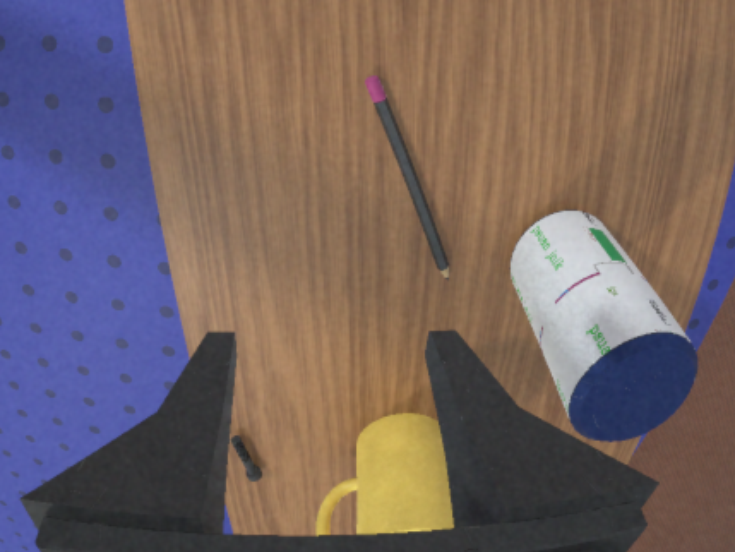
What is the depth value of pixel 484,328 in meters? 0.362
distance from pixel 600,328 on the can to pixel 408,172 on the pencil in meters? 0.127
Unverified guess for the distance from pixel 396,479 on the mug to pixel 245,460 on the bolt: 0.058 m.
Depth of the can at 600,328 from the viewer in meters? 0.234
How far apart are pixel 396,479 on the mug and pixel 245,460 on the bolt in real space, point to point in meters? 0.127
